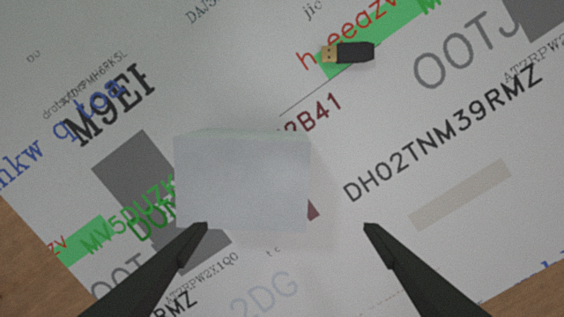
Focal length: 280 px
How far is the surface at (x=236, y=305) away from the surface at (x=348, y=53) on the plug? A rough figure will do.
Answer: About 10 in, straight-line.
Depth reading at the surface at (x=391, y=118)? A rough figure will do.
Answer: I'd estimate 9 in.
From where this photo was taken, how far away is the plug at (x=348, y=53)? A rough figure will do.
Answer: Maybe 9 in.
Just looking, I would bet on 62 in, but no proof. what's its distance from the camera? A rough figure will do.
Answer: Around 9 in.
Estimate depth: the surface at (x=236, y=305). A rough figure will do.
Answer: Somewhere near 11 in.
